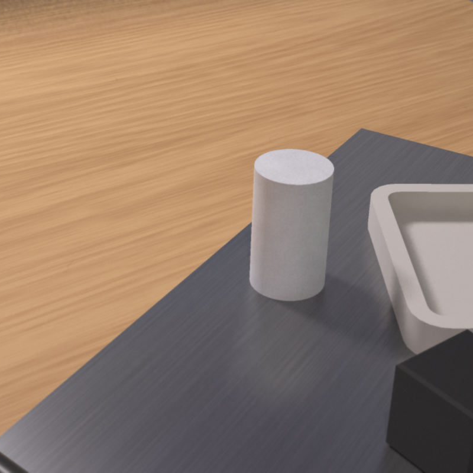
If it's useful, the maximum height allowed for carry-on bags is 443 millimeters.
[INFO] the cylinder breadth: 29 millimeters.
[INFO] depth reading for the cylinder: 384 millimeters.
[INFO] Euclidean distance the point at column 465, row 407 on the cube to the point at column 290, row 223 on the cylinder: 112 millimeters.
